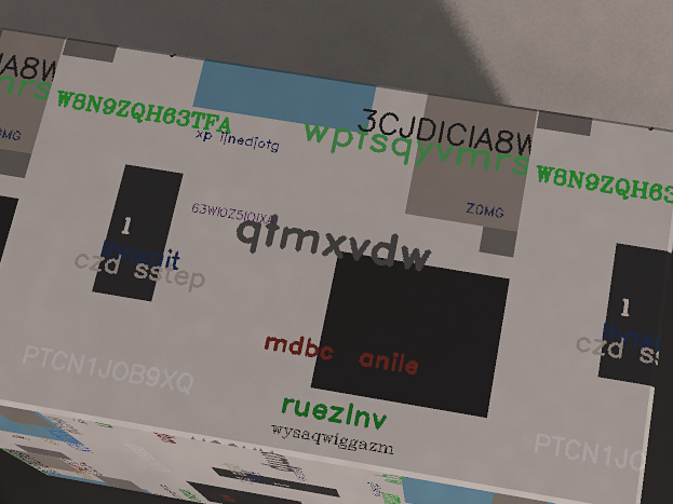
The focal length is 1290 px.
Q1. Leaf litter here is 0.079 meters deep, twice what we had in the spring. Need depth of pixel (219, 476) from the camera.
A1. 0.24 meters

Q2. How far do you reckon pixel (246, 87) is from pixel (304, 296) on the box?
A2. 0.039 meters

